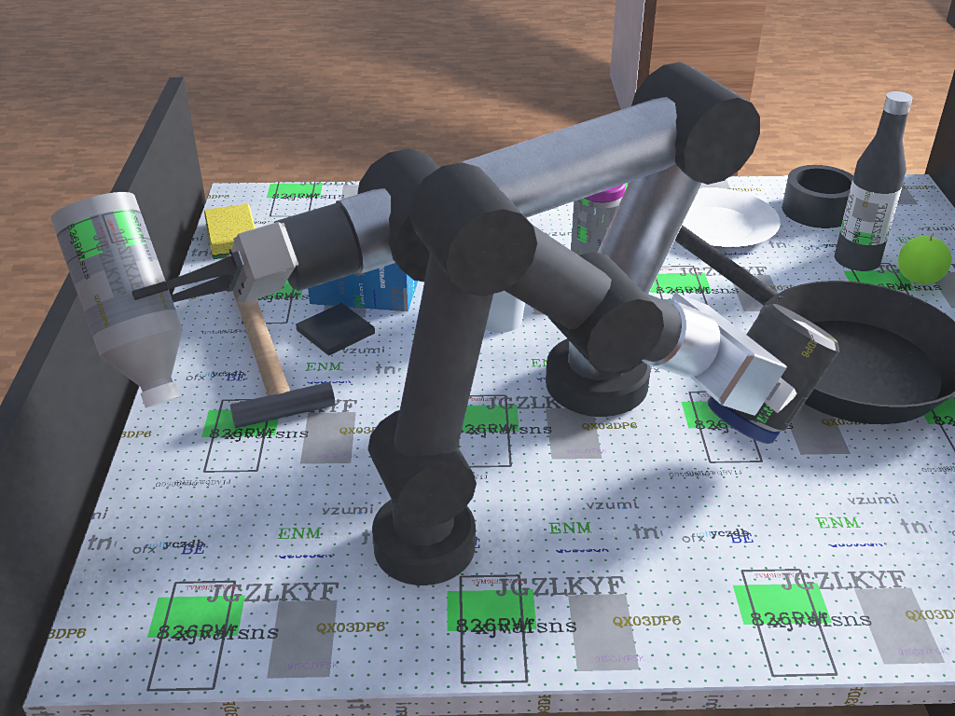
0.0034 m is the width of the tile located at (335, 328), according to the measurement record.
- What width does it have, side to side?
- It looks closer to 0.07 m, so I'd double-check that 0.0034 m.
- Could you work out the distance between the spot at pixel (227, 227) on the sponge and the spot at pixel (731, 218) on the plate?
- About 0.7 m
